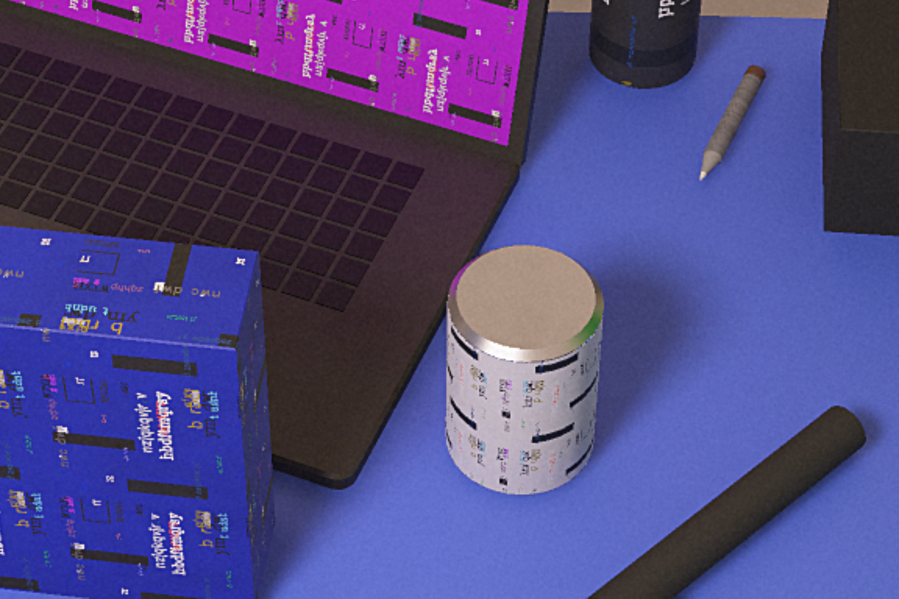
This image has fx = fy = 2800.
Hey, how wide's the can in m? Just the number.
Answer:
0.07
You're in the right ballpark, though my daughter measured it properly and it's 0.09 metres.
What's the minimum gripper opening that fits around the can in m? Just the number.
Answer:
0.09
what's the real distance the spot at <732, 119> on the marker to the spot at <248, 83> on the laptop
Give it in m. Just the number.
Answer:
0.34
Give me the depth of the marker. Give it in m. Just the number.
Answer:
1.92
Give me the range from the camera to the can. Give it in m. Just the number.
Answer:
1.62
